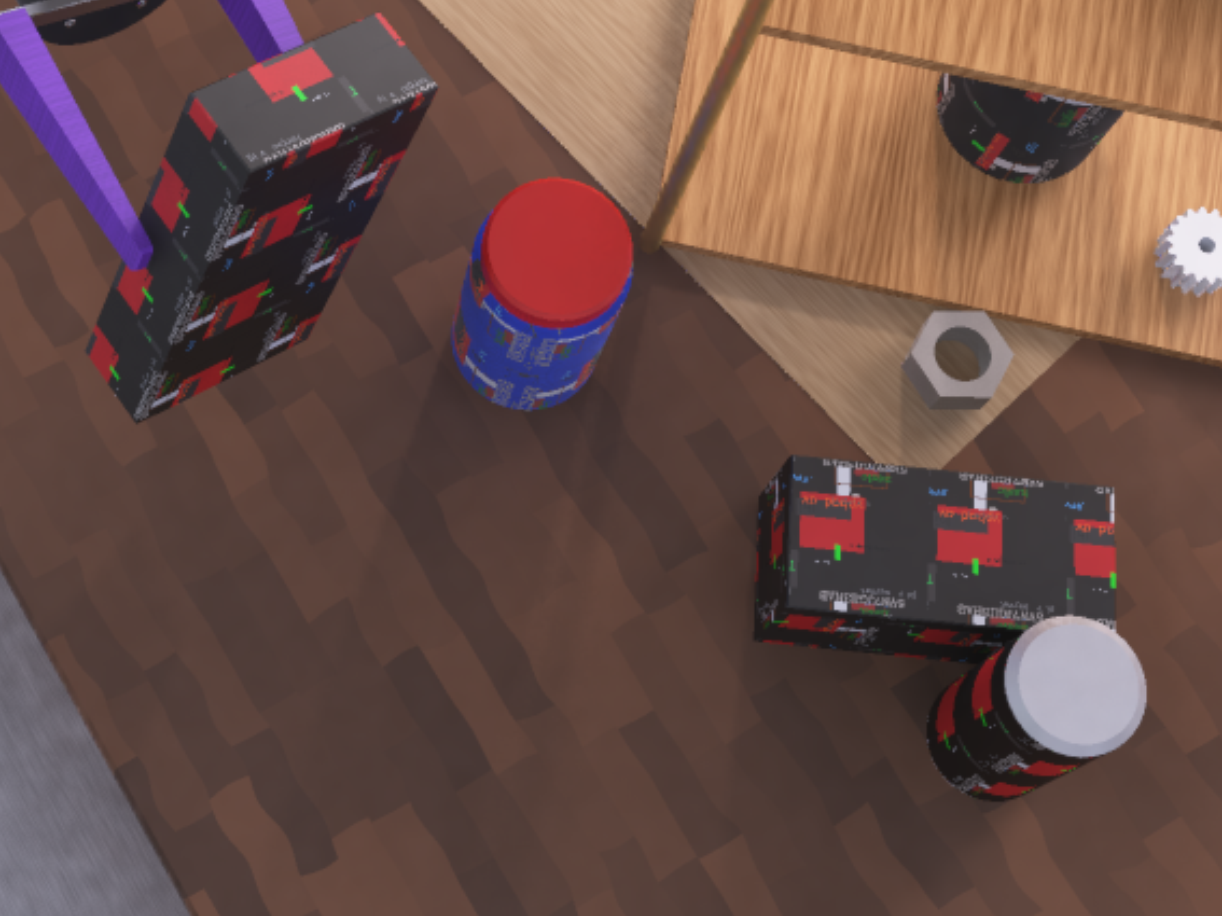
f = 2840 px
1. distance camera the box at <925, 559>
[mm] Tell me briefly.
The box at <925, 559> has a depth from the camera of 1140mm.
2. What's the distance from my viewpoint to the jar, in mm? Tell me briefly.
Relative to the camera, the jar sits at a depth of 1117mm.
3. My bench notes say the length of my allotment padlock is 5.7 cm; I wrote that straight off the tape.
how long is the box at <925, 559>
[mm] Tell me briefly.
The overall length of the box at <925, 559> works out to 142mm.
